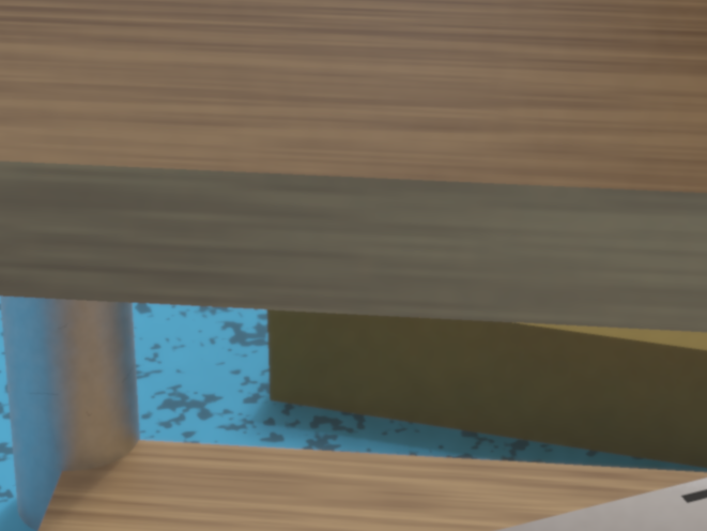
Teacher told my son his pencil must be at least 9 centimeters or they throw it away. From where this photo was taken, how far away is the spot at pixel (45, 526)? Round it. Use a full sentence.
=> The depth of the spot at pixel (45, 526) is 41 centimeters.
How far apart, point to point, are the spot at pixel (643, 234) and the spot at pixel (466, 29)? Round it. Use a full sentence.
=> The distance from the spot at pixel (643, 234) to the spot at pixel (466, 29) is 3 centimeters.
